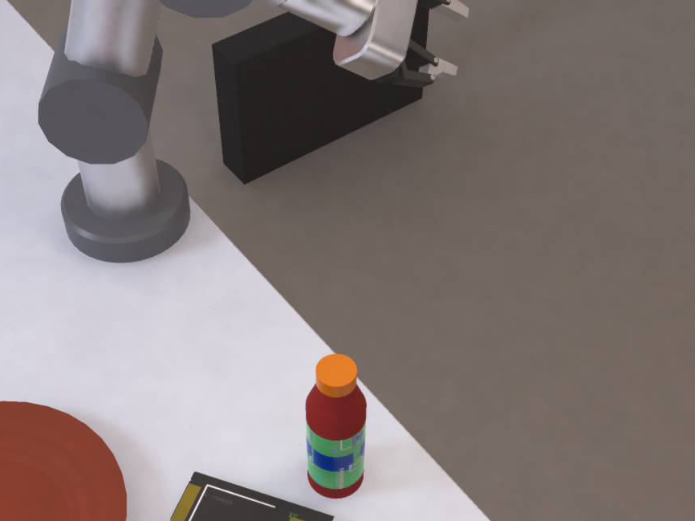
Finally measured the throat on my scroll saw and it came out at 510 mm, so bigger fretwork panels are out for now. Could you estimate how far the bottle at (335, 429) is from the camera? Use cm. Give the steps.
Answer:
True size ≈ 4.5 cm
Opposite edges: (306, 426), (365, 426)
Size in the image = 365 - 306 = 59 px
Focal length ≈ 1100 px
Depth = focal length × true size / size in the image = 1100 × 4.5 / 59 = 83.9 cm
